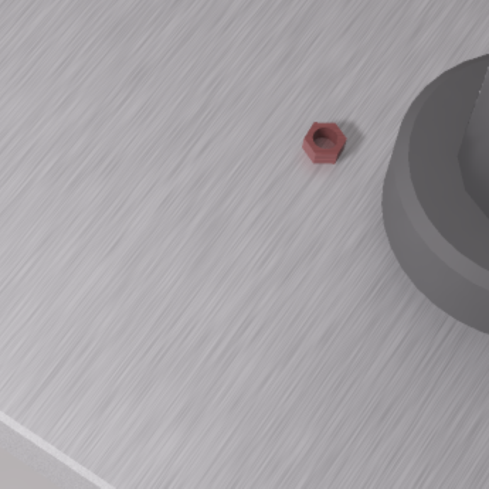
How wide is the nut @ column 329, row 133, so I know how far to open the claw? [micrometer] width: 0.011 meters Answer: 0.011 meters
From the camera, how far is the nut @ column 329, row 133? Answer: 0.458 meters
